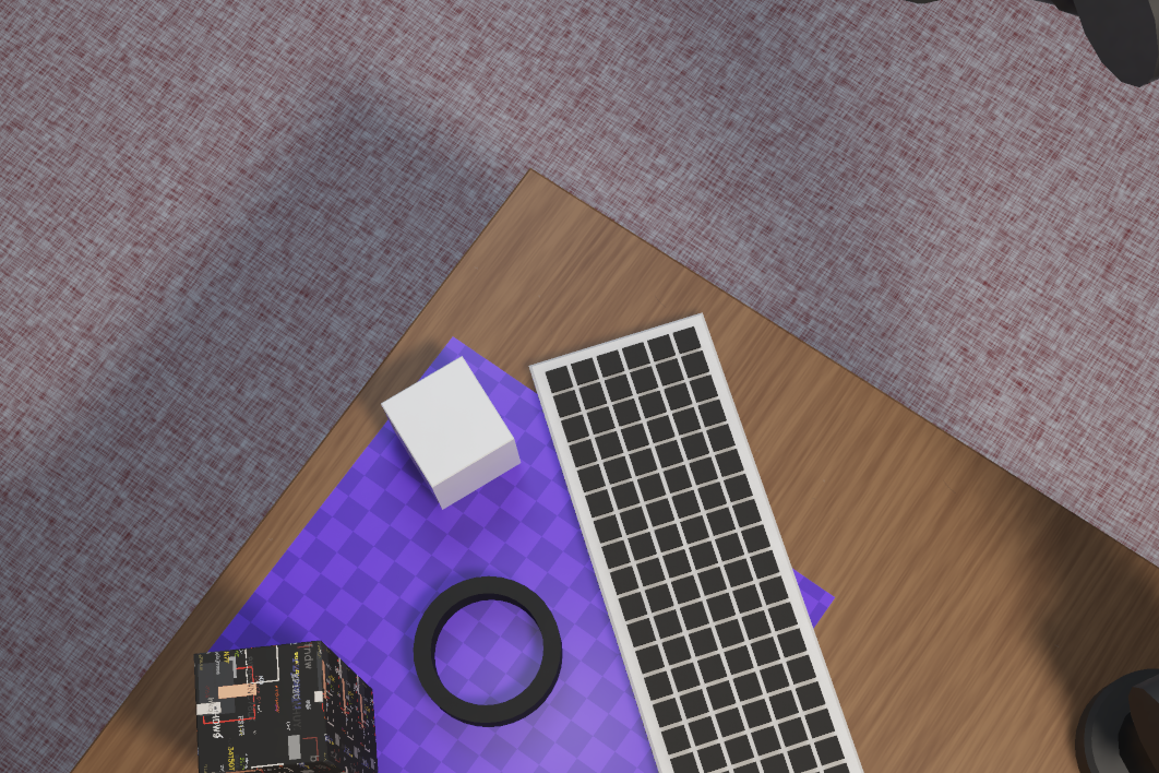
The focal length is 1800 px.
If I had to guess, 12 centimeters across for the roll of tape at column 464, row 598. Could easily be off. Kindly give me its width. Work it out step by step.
Distance from the camera ≈ 121.4 cm
Edge pixels: (436, 703), (541, 598)
Apparent size = √((541 − 436)² + (703 − 598)²) = 148 px
Actual size = distance from the camera × apparent size / focal length = 121.4 × 148 / 1800 = 10.0 cm
